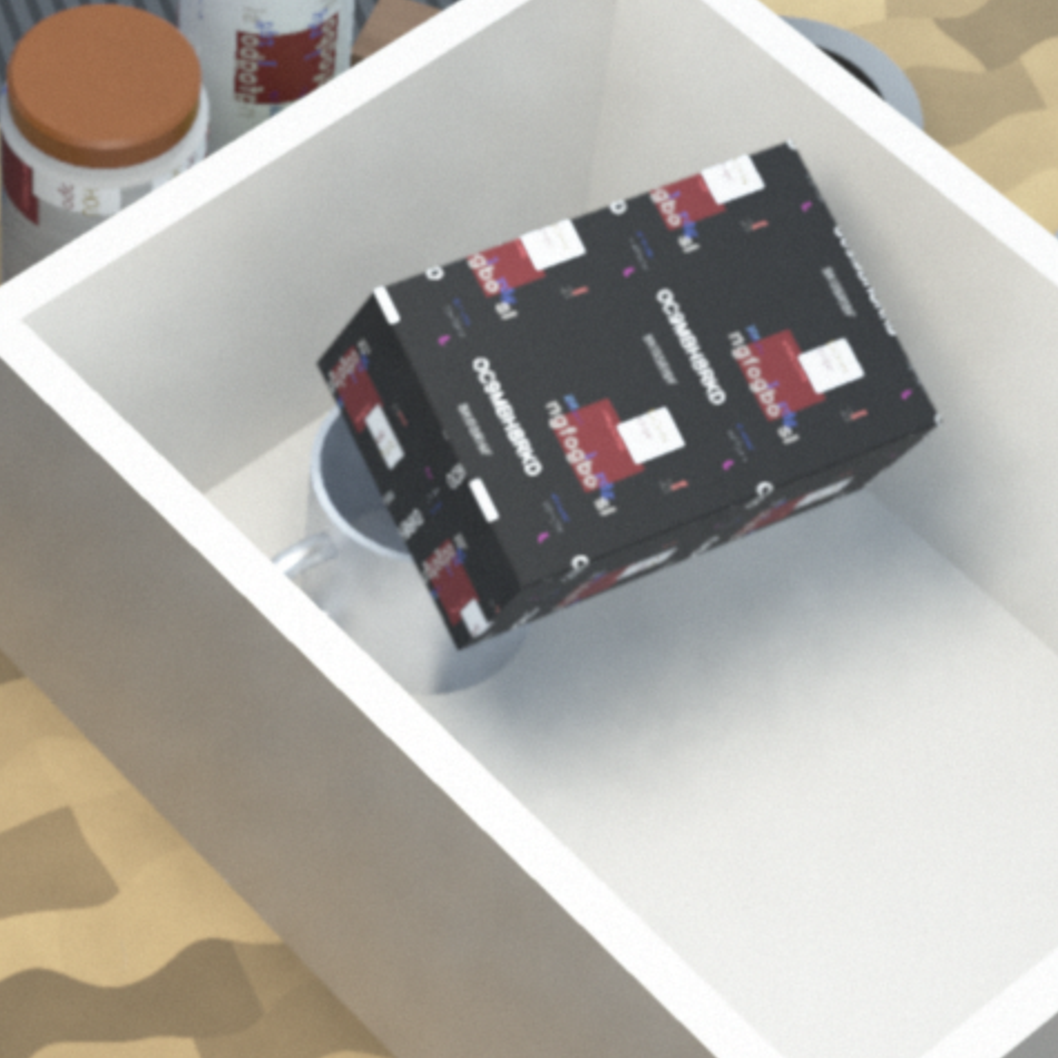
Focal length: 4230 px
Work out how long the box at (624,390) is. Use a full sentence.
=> Along its longest axis, the box at (624,390) measures 0.17 m.
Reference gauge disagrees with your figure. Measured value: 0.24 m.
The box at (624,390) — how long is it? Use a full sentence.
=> The span of the box at (624,390) along its longest direction is 0.24 m.
